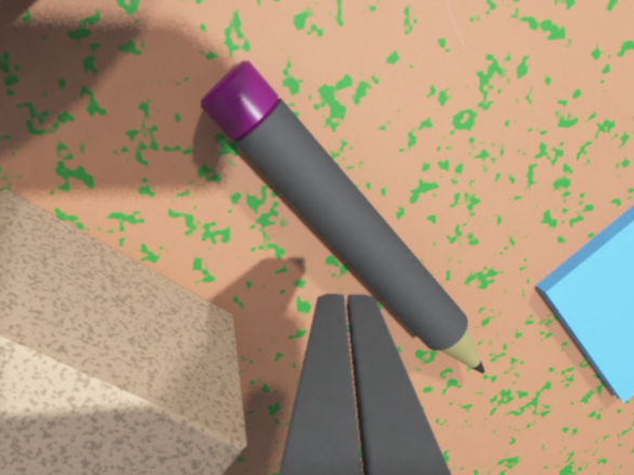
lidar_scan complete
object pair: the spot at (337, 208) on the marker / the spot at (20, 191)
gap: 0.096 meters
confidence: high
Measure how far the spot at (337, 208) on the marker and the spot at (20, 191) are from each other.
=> 0.096 meters.
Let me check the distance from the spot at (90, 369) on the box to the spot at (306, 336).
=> 0.094 meters.
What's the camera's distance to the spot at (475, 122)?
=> 0.171 meters.
